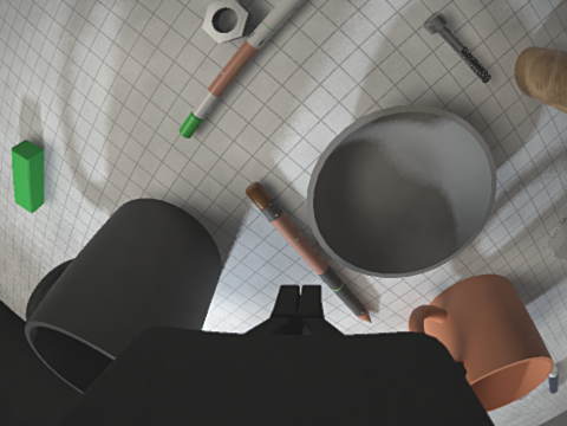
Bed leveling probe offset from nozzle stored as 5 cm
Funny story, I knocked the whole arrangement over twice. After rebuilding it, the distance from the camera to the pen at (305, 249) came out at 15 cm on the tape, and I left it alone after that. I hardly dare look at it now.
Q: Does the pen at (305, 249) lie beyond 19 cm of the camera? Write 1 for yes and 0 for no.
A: 0
